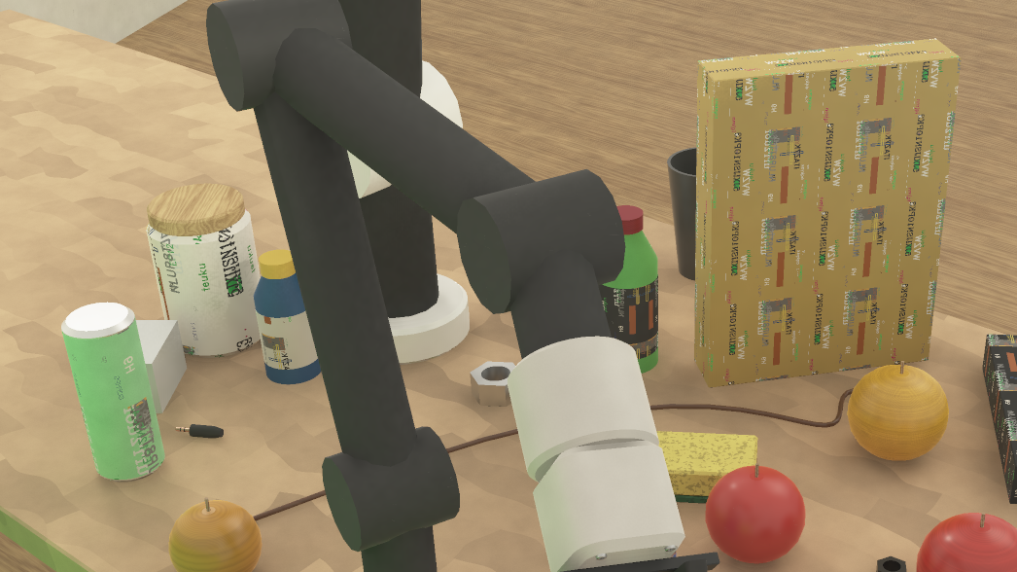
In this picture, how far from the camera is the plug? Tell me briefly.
About 1.186m.

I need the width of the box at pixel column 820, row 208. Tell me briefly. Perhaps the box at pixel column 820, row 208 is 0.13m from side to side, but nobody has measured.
roughly 0.202m

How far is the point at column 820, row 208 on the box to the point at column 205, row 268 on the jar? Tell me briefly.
~0.52m

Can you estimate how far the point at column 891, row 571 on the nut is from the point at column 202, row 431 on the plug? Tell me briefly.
About 0.558m apart.

